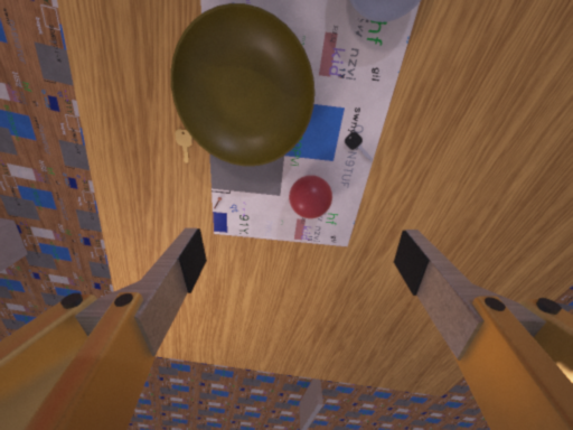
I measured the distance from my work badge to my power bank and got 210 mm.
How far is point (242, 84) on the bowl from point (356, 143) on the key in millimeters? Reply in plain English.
Going straight from point (242, 84) on the bowl to point (356, 143) on the key covers 180 mm.
